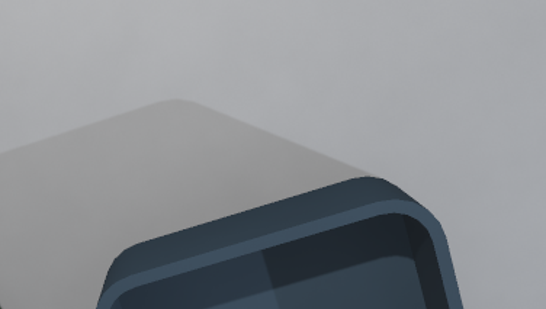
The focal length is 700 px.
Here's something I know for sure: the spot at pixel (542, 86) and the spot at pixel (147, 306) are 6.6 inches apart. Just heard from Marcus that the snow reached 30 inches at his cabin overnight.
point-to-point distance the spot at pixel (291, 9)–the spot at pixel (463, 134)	3.1 inches.
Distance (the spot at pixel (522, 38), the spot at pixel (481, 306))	4 inches.
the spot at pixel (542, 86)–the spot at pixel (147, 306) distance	6.6 inches.
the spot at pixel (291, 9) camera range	10.2 inches.
